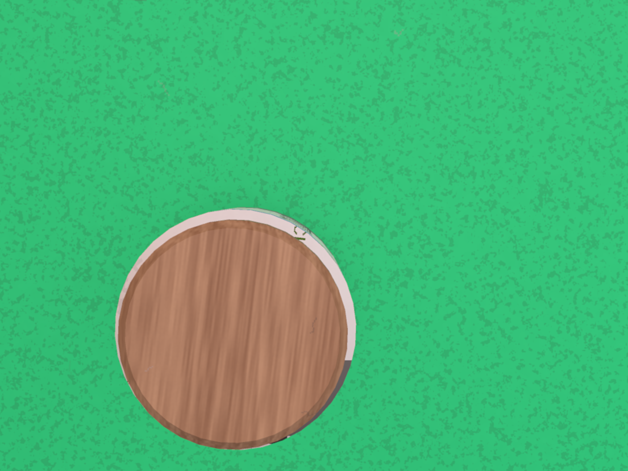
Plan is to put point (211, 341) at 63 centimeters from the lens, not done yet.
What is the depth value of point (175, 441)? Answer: About 58 centimeters
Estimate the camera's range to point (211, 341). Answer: About 47 centimeters
